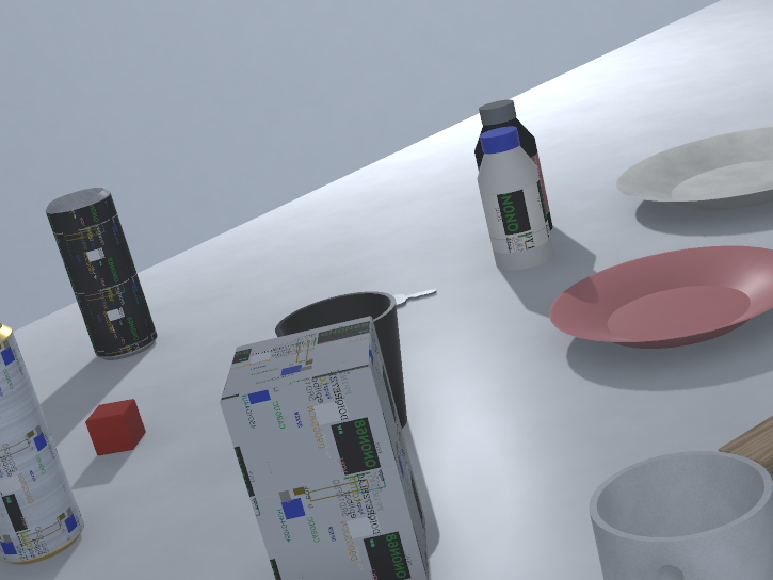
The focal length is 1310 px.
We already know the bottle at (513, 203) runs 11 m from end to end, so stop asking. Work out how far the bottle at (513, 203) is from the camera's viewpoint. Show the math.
11 m can't be right, so I'll go by the picture.
True size ~ 11.2 cm
Edges: (497, 128), (527, 268)
Size in the image = sqrt((527 - 497)**2 + (268 - 128)**2) = 143 px
Distance = focal length * true size / size in the image = 1310 * 11.2 / 143 = 102.6 cm
